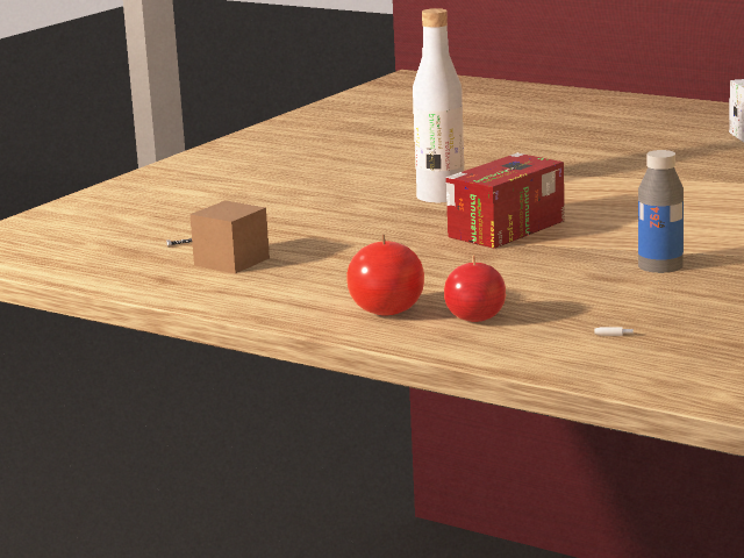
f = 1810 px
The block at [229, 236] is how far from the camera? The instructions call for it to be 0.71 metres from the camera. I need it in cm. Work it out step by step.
Real size ≈ 8.2 cm
Edge pixels: (192, 239), (266, 233)
Apparent size = sqrt((266 - 192)^2 + (239 - 233)^2) = 74 px
Depth = focal length * real size / apparent size = 1810 * 8.2 / 74 = 200.6 cm
